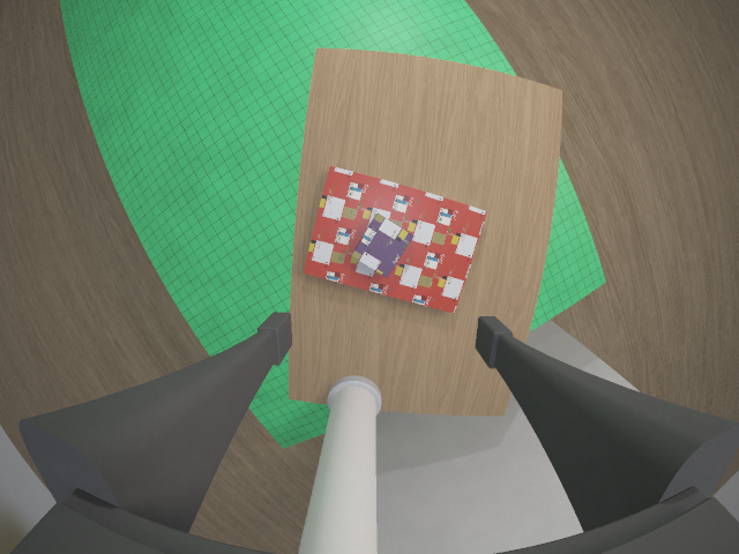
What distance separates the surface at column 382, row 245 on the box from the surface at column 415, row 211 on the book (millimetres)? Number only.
67
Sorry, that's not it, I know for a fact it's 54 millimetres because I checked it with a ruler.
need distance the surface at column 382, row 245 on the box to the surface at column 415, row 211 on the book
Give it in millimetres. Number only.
54
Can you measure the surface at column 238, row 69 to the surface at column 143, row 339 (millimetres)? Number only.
1166
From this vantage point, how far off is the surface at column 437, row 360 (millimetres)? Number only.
421
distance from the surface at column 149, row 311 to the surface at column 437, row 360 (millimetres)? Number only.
1122
